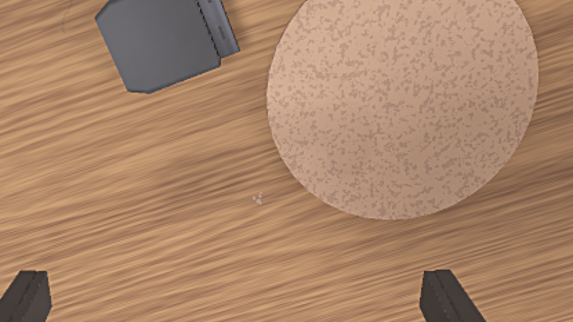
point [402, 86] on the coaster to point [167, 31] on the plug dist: 8 cm
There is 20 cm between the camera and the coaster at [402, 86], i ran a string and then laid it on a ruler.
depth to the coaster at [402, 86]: 20 cm
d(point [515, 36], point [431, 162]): 5 cm
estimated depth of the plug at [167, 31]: 18 cm
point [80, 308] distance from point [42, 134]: 7 cm
